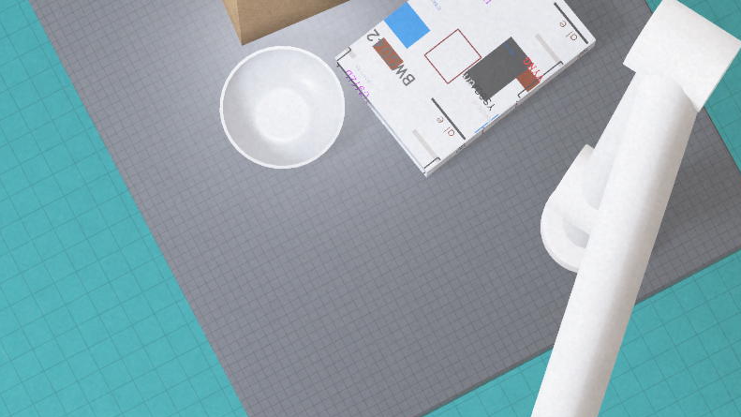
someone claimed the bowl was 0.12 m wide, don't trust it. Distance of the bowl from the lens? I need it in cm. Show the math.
Actual span ≈ 12.7 cm
Edge pixels: (220, 107), (344, 107)
Apparent span = 344 − 220 = 124 px
Focal length ≈ 3230 px
Distance from the camera = focal length × actual span ÷ apparent span = 3230 × 12.7 ÷ 124 = 330.8 cm
